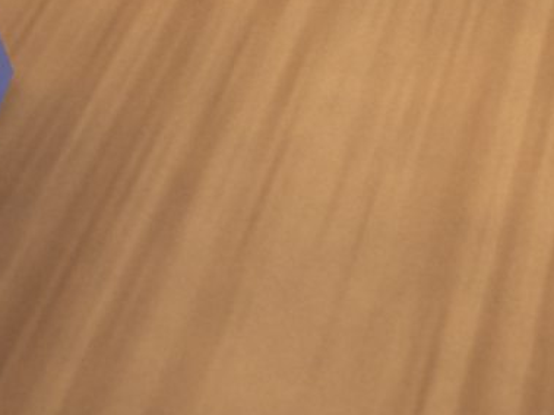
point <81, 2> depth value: 17cm
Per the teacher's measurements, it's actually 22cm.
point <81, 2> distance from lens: 22cm
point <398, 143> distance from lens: 20cm
